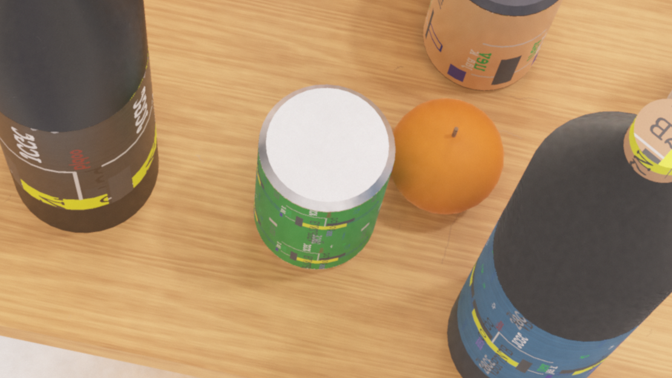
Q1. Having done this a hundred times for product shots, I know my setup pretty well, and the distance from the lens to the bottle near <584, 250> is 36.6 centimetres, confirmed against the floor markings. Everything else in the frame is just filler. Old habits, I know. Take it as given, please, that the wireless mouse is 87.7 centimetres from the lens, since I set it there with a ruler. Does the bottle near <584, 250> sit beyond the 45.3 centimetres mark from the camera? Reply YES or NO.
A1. NO

